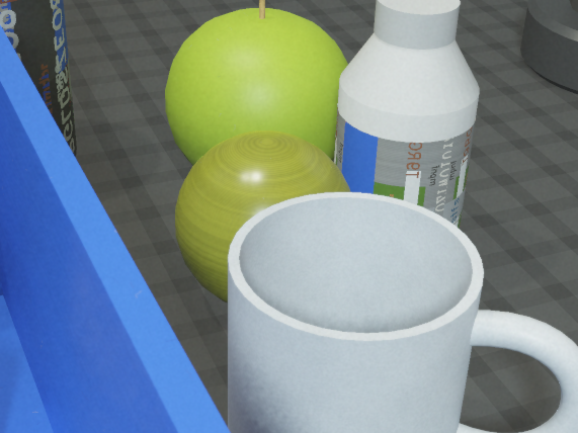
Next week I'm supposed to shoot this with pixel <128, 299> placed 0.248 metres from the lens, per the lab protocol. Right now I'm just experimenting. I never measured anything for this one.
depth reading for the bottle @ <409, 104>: 0.359 metres.
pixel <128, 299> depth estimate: 0.193 metres.
